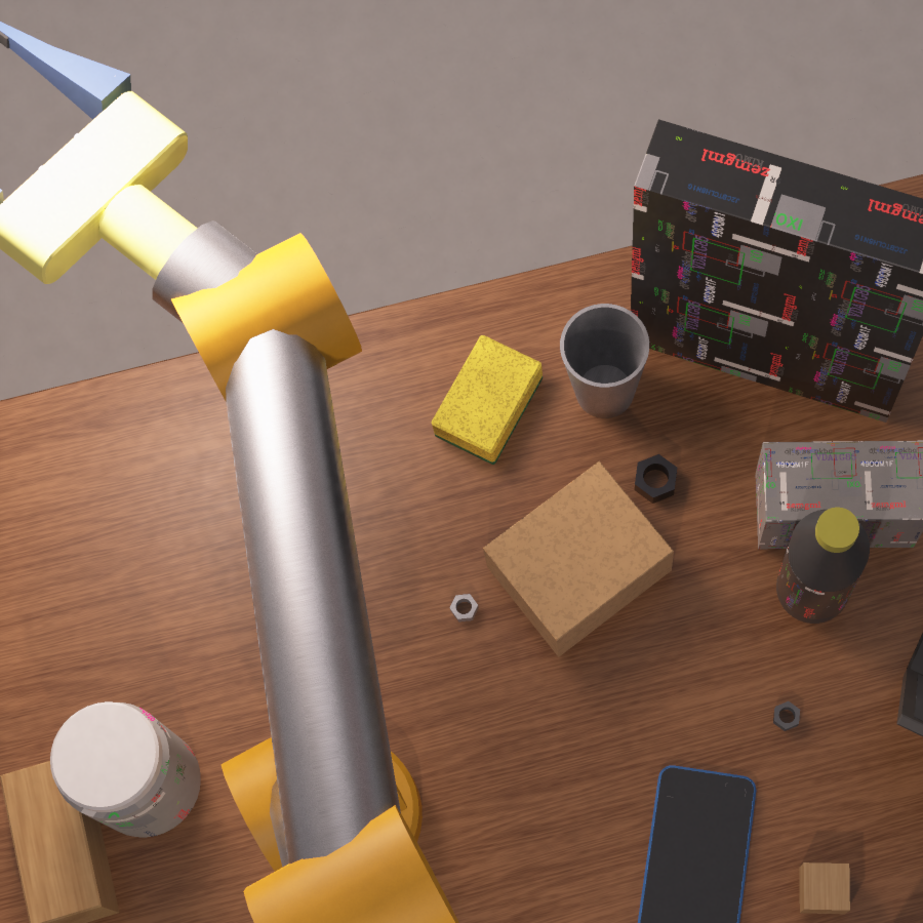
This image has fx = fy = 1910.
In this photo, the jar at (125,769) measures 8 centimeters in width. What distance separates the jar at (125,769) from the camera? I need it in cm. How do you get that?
Actual size = 8.0 cm (given)
Endpoints: (93, 818), (157, 721)
Size in pixels = √((157 - 93)² + (818 - 721)²) = 116 px
Depth = focal length × actual size / size in pixels = 1910 × 8.0 / 116 = 131.7 cm
